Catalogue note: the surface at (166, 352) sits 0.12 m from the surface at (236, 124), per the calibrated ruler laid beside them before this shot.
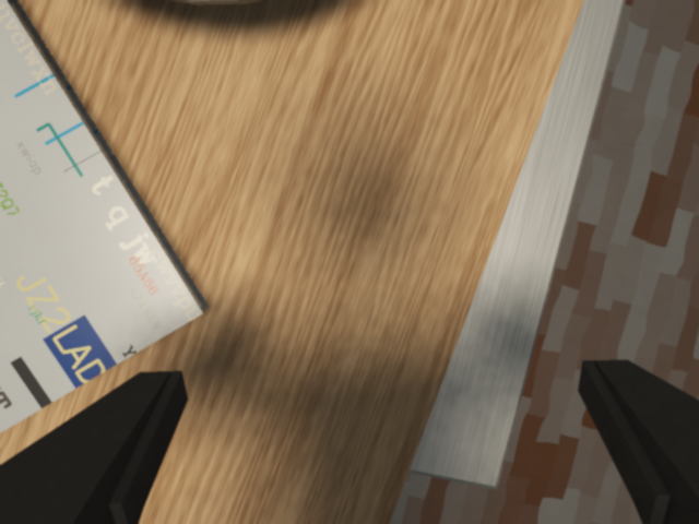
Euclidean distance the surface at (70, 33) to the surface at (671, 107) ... 1.323 m.
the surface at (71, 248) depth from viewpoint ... 0.265 m.
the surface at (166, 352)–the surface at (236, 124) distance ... 0.12 m.
